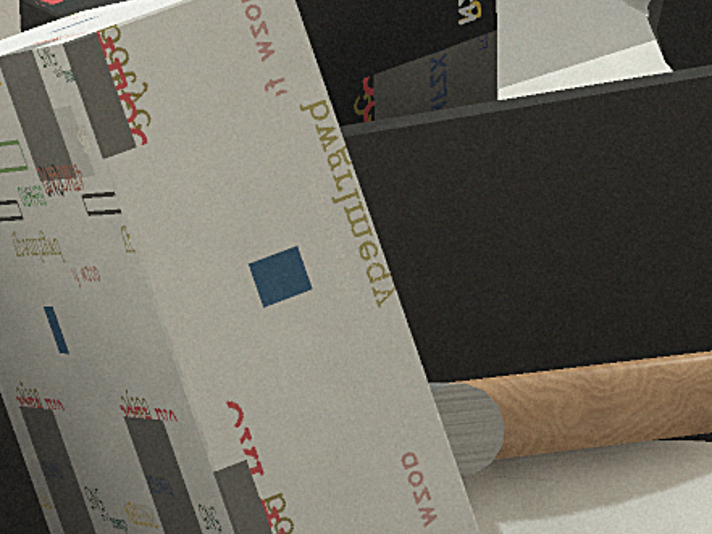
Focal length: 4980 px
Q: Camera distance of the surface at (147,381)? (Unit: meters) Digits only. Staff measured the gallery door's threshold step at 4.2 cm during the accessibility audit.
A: 1.26
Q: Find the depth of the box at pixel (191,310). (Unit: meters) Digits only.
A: 1.23
